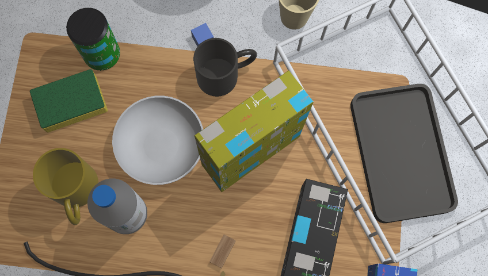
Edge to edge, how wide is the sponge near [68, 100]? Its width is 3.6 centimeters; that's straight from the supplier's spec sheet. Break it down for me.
True span = 3.6 cm, as given
There's nothing to calculate: the width is 3.6 cm.
